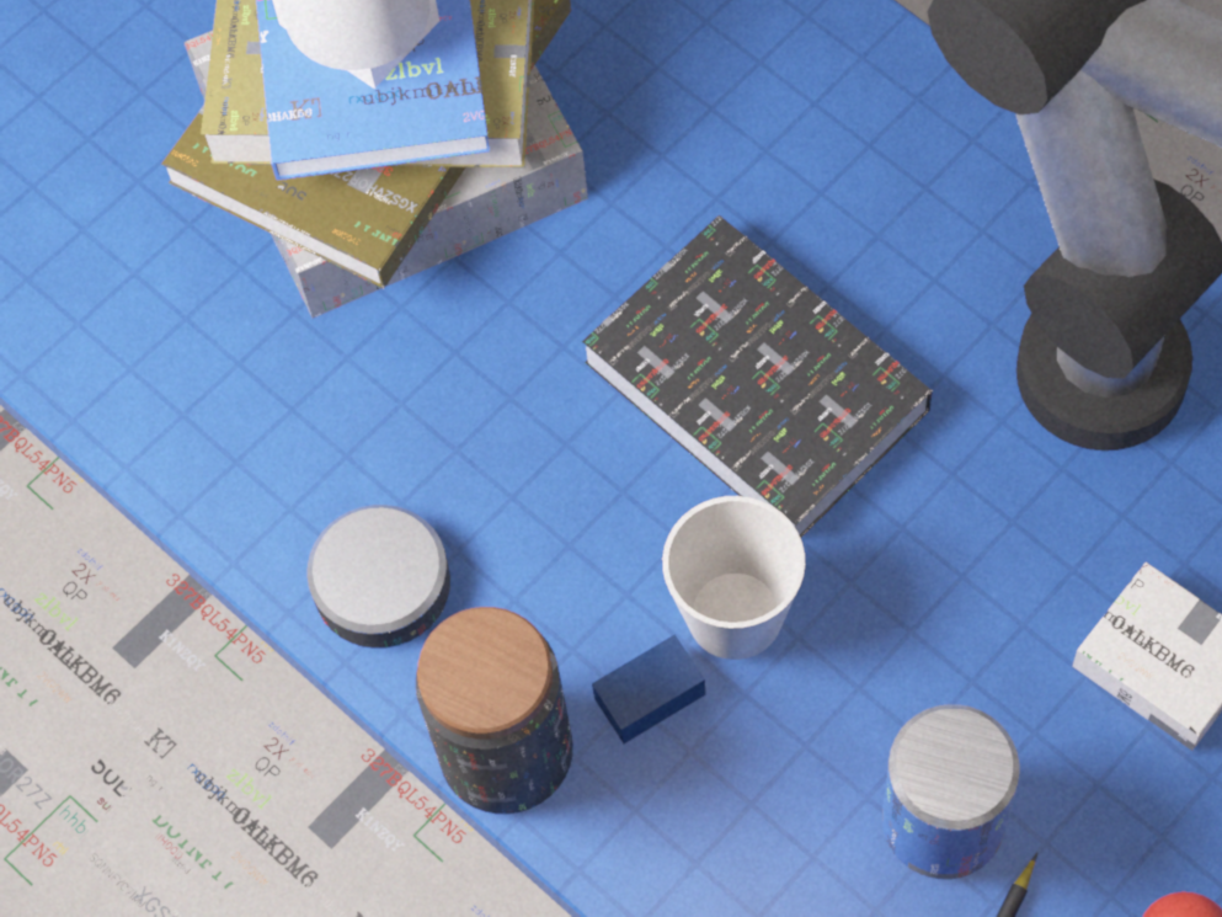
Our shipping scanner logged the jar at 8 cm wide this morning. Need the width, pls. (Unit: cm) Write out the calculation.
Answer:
True size ~ 8.0 cm, as given
There's nothing to calculate: the width is 8.0 cm.
